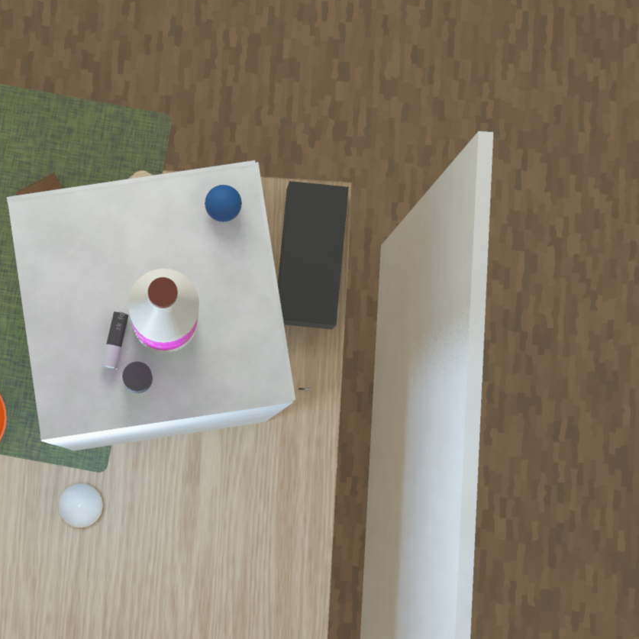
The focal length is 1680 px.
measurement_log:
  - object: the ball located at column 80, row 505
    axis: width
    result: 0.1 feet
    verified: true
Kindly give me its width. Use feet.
0.1 feet
